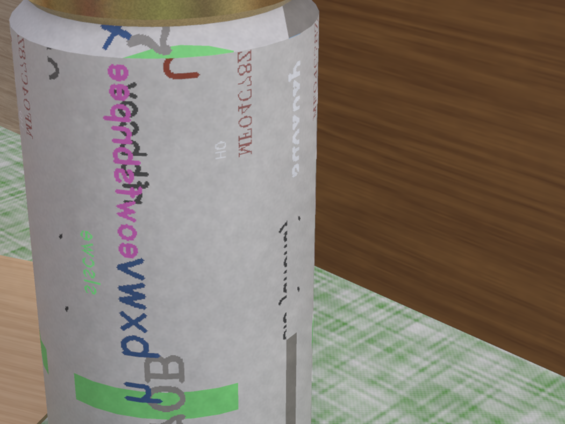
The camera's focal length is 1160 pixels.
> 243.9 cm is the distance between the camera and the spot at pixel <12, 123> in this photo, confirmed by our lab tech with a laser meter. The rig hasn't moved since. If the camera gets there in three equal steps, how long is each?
Going by the figure you gave, it's 81.3 cm.
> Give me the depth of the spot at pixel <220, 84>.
The camera is 23.1 cm from the spot at pixel <220, 84>.
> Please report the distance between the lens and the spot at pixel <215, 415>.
26.4 cm from the camera.
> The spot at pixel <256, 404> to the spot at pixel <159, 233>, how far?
Straight line: 5.2 cm.
